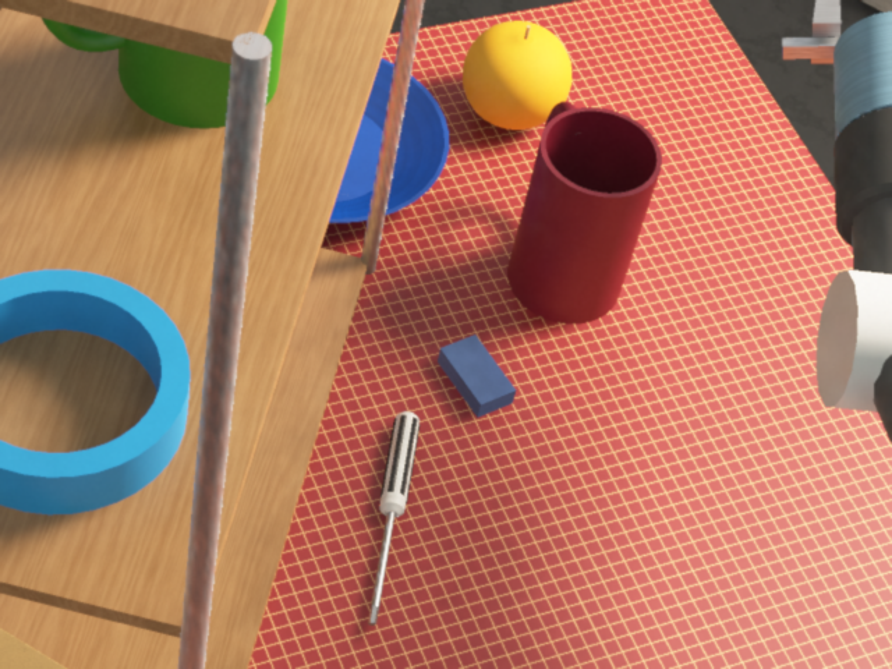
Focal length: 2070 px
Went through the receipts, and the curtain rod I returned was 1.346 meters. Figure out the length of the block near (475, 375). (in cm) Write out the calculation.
Distance: about 118.4 cm
Edges: (453, 343), (499, 408)
Size in the image = sqrt((499 - 453)^2 + (408 - 343)^2) = 80 px
Actual size = distance * size in the image / focal length = 118.4 * 80 / 2070 = 4.6 cm
